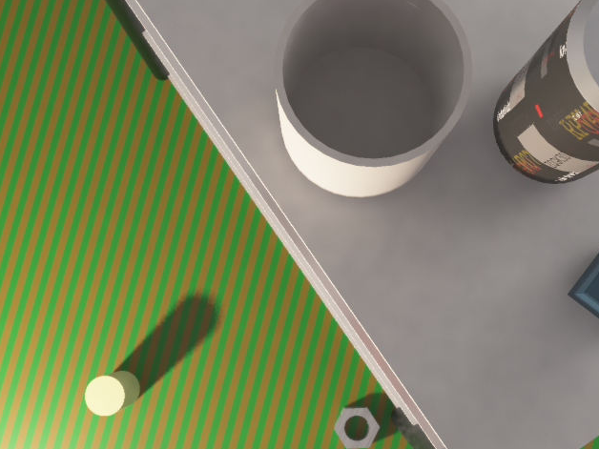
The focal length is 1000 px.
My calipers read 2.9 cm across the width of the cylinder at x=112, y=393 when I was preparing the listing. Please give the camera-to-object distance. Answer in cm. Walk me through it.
Actual span ≈ 2.9 cm (as stated)
Edges: (104, 376), (120, 409)
Apparent span = √((120 − 104)² + (409 − 376)²) = 37 px
Depth = focal length × actual span / apparent span = 1000 × 2.9 / 37 = 78.4 cm
